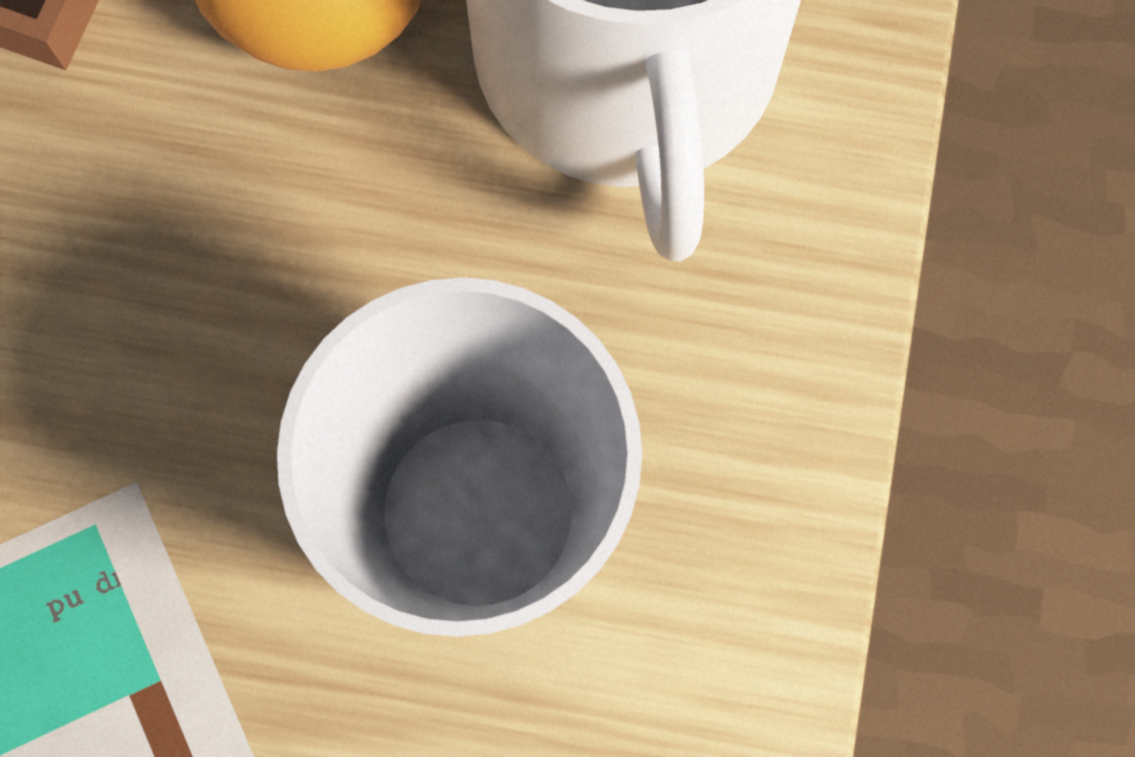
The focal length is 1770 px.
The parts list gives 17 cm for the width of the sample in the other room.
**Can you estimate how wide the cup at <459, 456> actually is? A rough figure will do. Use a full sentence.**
The span of the cup at <459, 456> from edge to edge is 8 cm.

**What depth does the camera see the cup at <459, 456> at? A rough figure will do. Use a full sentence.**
The depth at the cup at <459, 456> is 46 cm.

